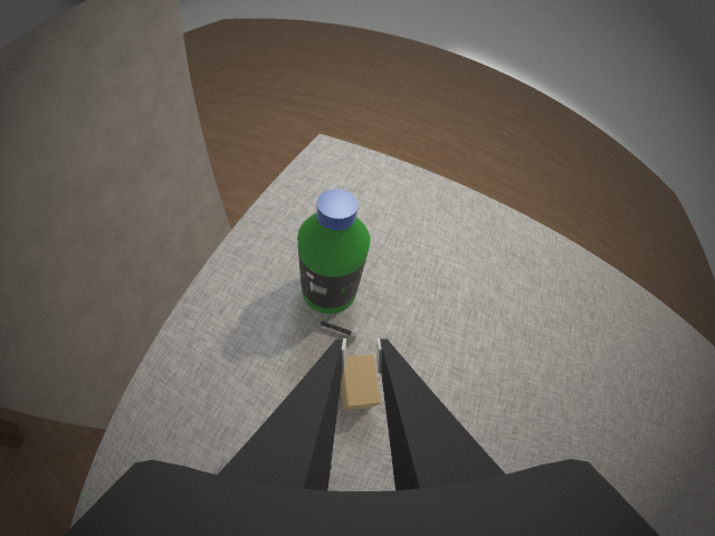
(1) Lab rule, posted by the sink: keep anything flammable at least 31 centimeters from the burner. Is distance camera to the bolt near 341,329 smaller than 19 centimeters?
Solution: No.
